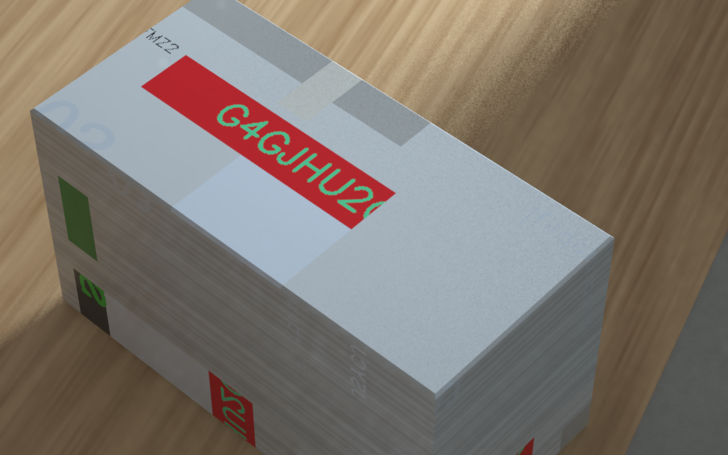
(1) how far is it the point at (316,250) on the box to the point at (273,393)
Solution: 45 mm
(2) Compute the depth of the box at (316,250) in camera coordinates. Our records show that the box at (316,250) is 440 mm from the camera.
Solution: 440 mm
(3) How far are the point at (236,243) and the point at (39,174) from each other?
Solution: 132 mm
